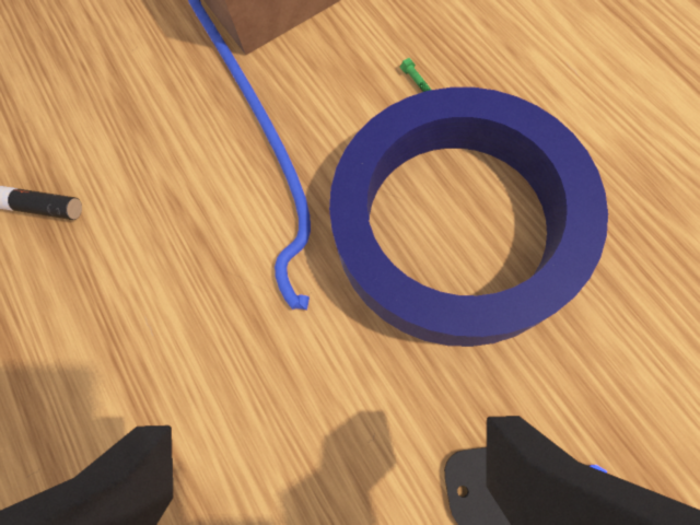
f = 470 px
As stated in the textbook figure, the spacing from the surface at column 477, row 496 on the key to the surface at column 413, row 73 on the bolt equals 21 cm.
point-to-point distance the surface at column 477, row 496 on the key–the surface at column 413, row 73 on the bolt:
21 cm.
